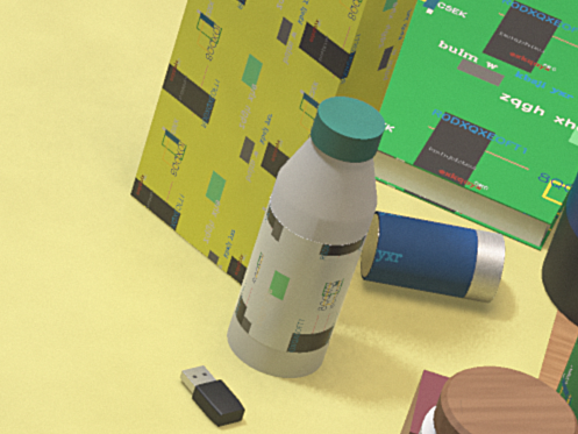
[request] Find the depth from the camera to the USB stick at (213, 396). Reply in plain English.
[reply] Relative to the camera, the USB stick at (213, 396) sits at a depth of 1.55 m.
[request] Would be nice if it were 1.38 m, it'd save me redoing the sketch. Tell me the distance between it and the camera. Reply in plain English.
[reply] The depth of the USB stick at (213, 396) is 1.55 m.
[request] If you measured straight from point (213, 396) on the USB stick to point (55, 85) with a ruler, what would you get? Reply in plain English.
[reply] Between point (213, 396) on the USB stick and point (55, 85), the distance is 0.24 m.
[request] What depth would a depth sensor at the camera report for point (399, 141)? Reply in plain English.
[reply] Point (399, 141) sits 1.73 m from the camera.
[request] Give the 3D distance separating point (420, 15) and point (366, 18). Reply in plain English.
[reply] Point (420, 15) and point (366, 18) are 0.29 m apart.
